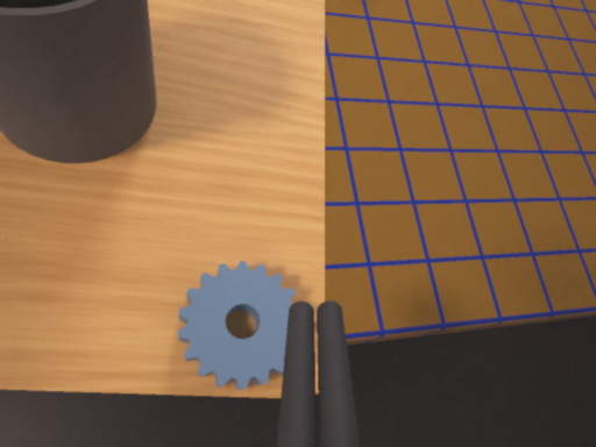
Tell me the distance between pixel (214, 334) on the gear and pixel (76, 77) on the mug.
~12 cm
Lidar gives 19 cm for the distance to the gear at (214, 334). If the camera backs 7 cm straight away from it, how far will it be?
26 cm
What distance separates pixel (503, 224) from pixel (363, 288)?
~11 cm
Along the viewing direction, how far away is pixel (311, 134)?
~26 cm
